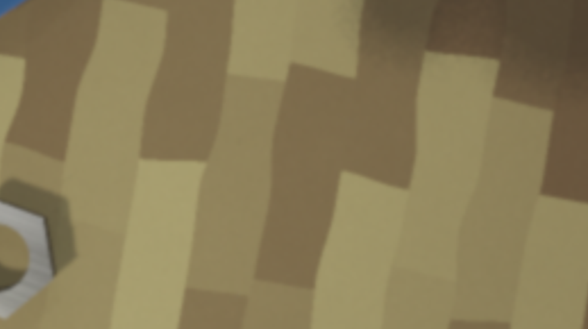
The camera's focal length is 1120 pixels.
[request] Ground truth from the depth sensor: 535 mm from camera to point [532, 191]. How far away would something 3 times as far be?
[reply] 1605 mm.
